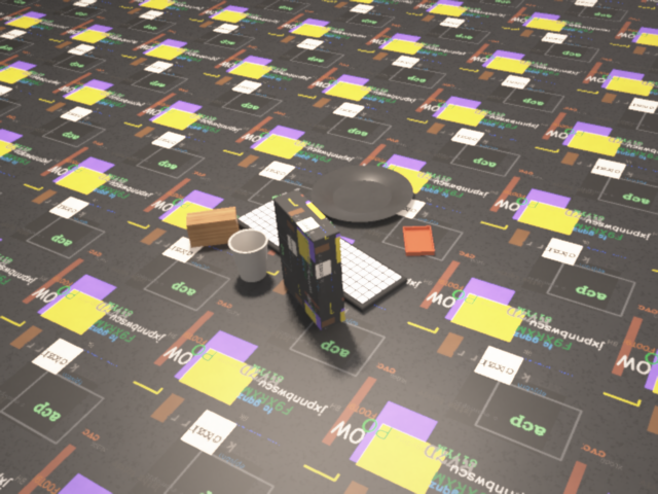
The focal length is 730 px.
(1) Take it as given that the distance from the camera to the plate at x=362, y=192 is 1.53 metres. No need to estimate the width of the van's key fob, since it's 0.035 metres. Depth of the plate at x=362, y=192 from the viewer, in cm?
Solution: The camera depth at the plate at x=362, y=192 is 153 cm.
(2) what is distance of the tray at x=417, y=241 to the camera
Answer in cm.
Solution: Along the camera's viewing axis, the tray at x=417, y=241 is 139 cm out.
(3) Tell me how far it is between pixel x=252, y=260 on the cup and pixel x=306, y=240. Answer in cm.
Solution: The segment joining pixel x=252, y=260 on the cup and pixel x=306, y=240 has a length of 20 cm.
